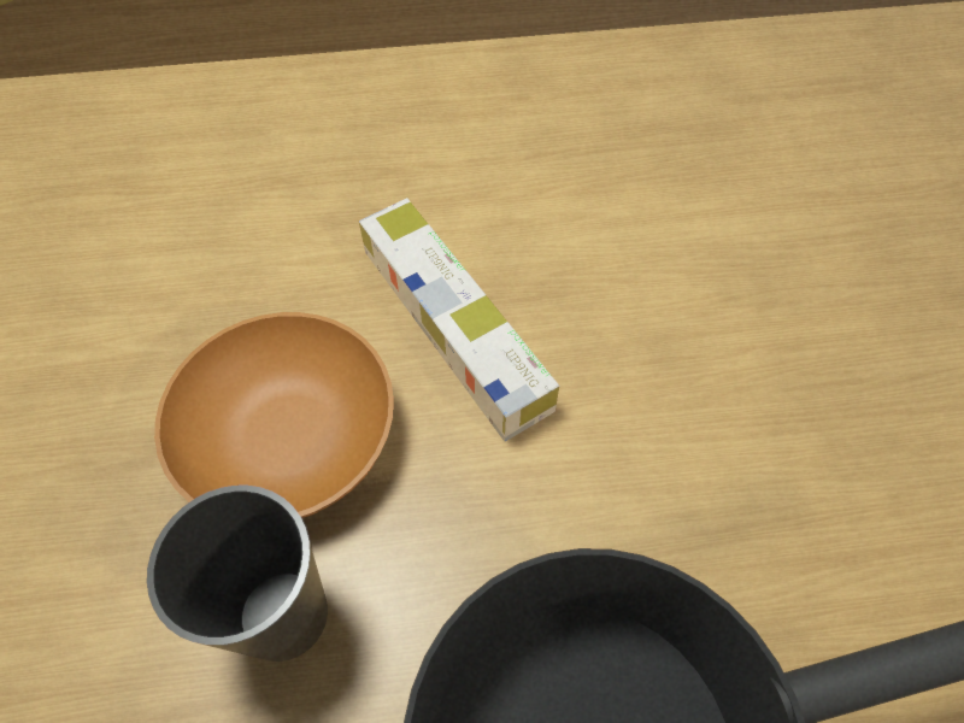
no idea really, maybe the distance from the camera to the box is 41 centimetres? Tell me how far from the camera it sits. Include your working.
Real size ≈ 4.8 cm
Edge pixels: (427, 337), (485, 295)
Size in pixels = √((485 − 427)² + (337 − 295)²) = 72 px
Focal length ≈ 750 px
Depth = focal length × real size ÷ size in pixels = 750 × 4.8 ÷ 72 = 50.0 cm
